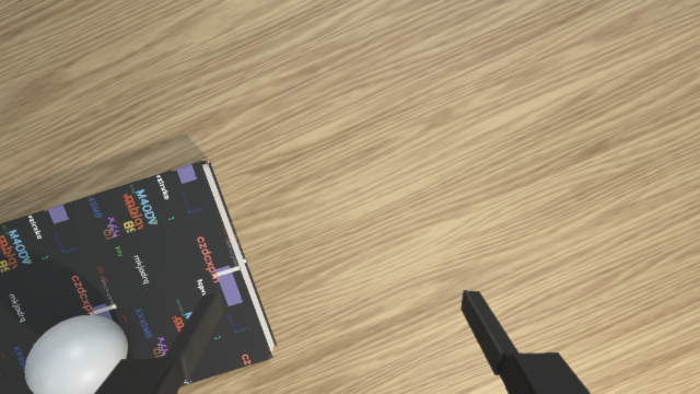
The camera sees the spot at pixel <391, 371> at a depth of 30 cm.
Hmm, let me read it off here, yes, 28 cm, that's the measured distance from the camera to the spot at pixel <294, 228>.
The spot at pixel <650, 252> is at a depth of 29 cm.
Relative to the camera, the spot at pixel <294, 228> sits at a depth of 28 cm.
